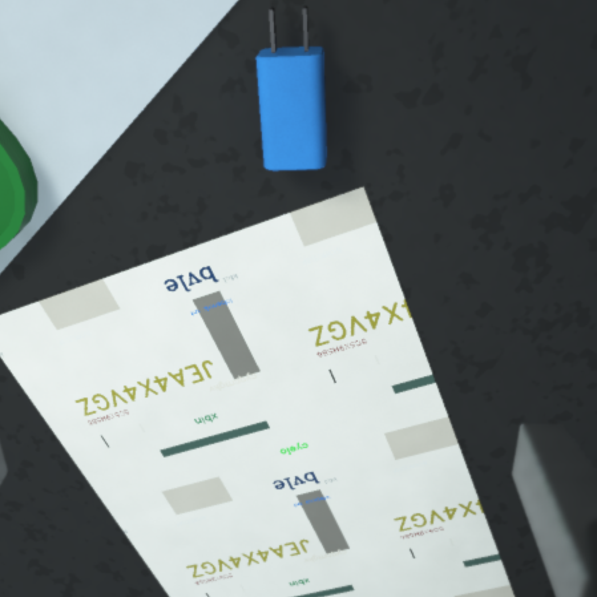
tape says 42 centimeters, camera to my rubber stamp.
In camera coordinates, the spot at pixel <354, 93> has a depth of 28.7 centimeters.
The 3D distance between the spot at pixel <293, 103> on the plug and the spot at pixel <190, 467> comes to 22 centimeters.
